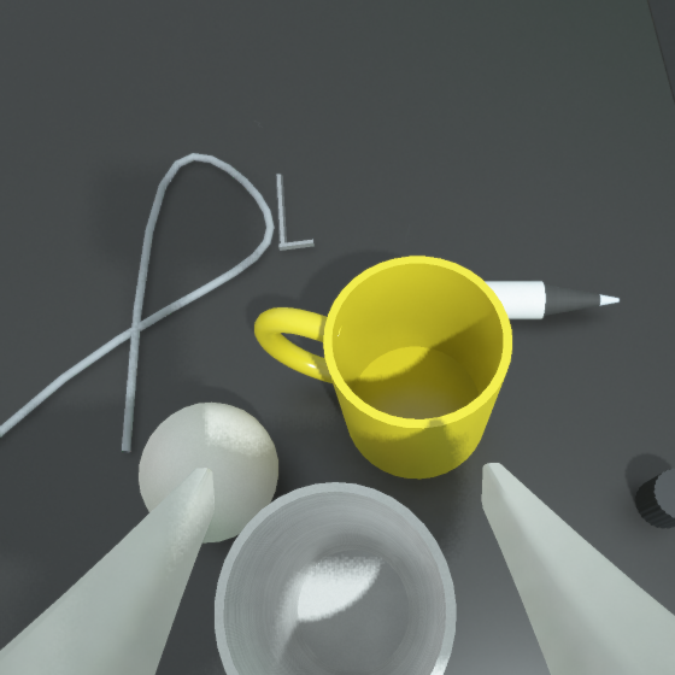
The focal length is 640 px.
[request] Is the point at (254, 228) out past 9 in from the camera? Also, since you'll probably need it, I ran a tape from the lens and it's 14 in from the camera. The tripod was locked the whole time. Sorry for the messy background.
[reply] Yep
